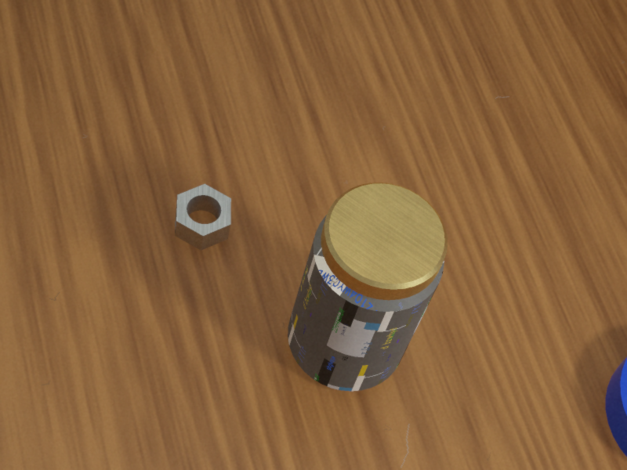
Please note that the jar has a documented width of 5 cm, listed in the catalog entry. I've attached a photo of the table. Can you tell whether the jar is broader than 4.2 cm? yes
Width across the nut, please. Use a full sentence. Width-wise, the nut comes in at 2.4 cm.
